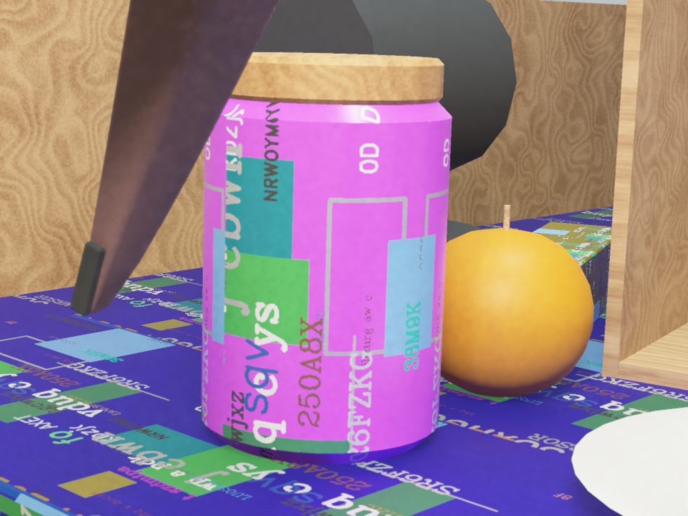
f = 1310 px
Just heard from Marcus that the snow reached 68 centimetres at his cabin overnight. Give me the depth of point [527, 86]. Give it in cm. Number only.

123.3

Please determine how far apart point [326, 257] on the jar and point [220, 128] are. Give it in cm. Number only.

5.7

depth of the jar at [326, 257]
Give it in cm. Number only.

42.6

